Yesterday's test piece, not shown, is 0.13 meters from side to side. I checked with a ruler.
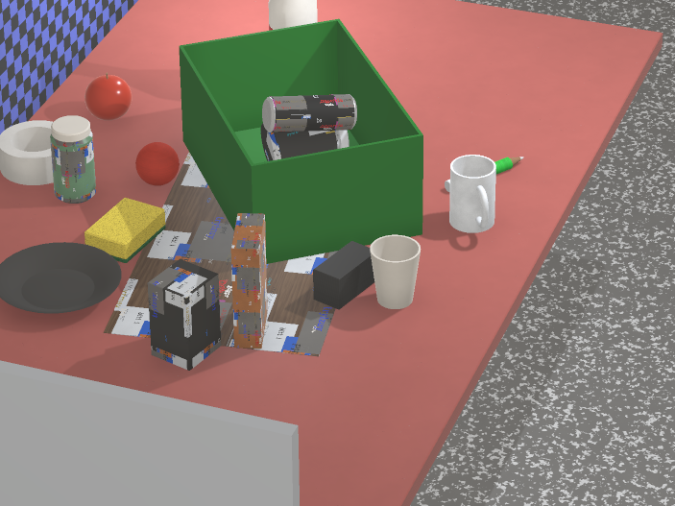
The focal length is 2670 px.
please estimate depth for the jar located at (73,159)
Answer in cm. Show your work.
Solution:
Actual size ≈ 6.2 cm
Edges: (52, 160), (93, 158)
Size in the image = √((93 − 52)² + (160 − 158)²) = 41 px
Depth = focal length × actual size ÷ size in the image = 2670 × 6.2 ÷ 41 = 403.8 cm
